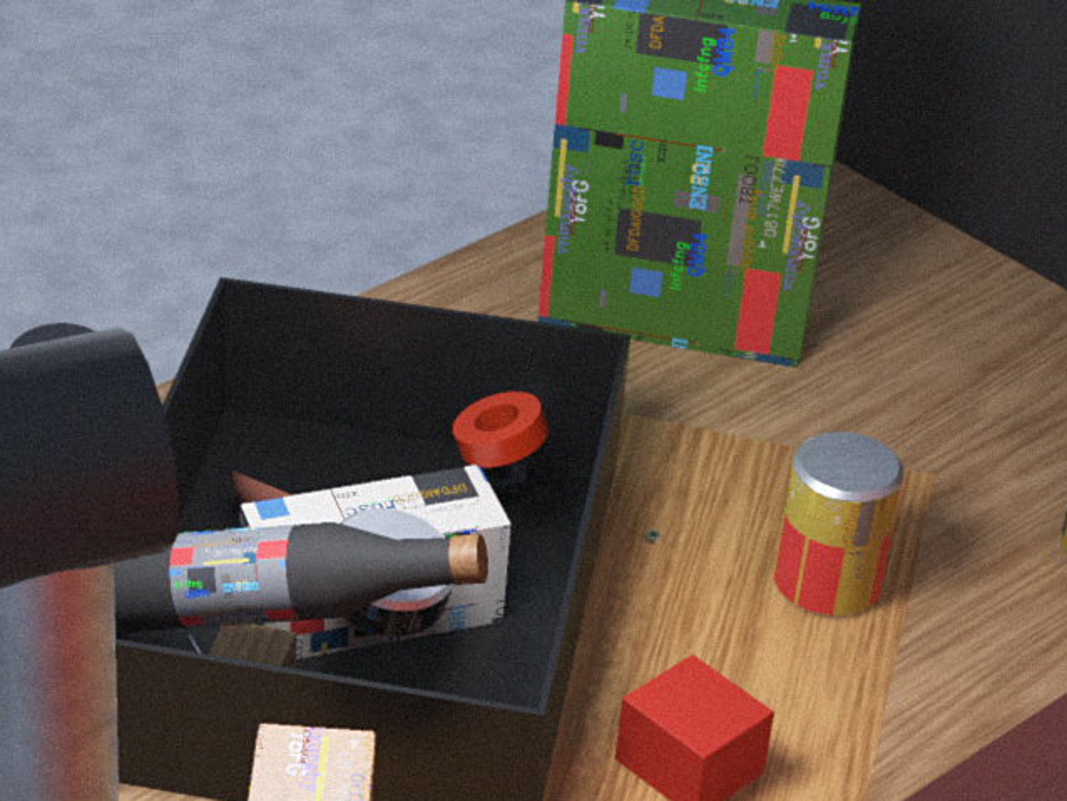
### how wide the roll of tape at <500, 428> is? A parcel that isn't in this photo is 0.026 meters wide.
Looks like 0.06 meters.

